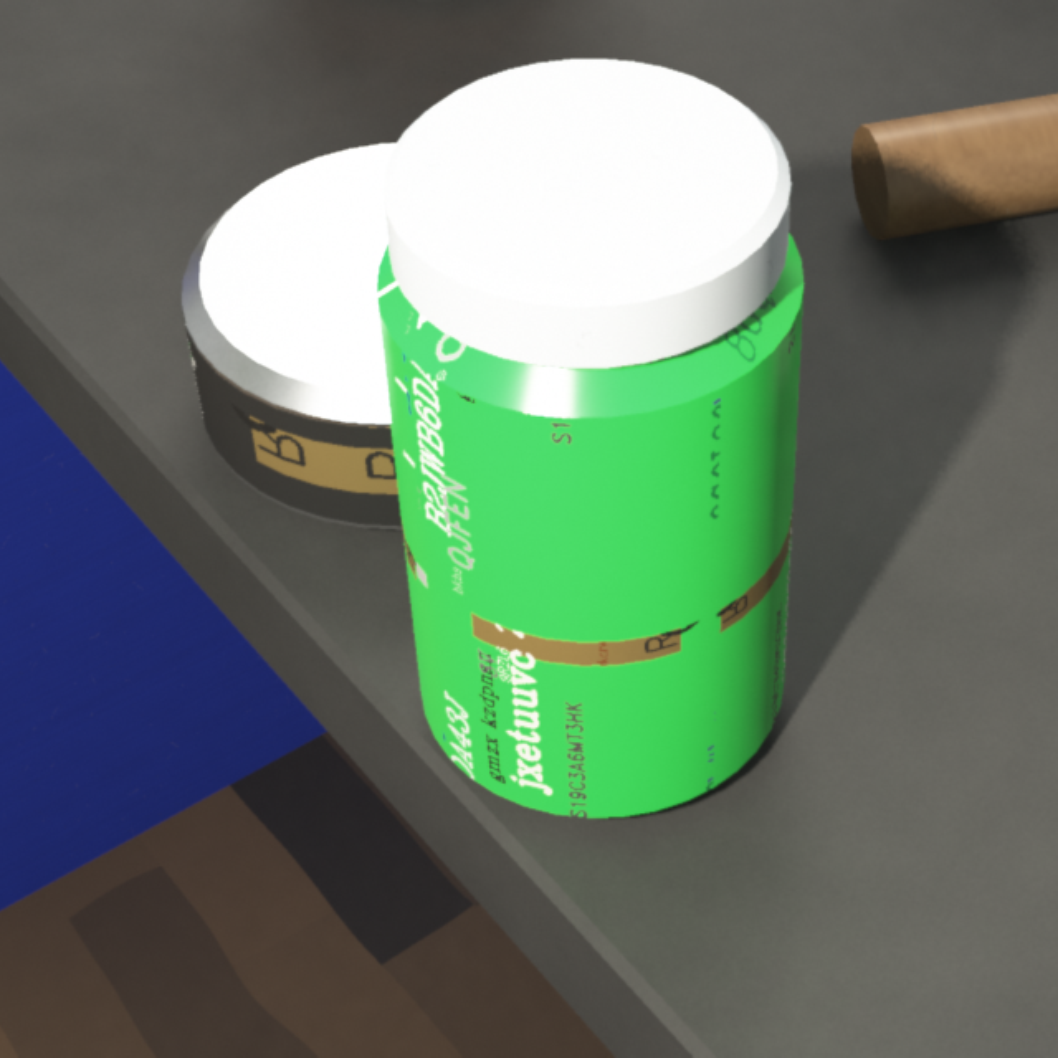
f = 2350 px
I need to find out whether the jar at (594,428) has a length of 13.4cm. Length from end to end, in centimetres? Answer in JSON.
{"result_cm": 12.4}
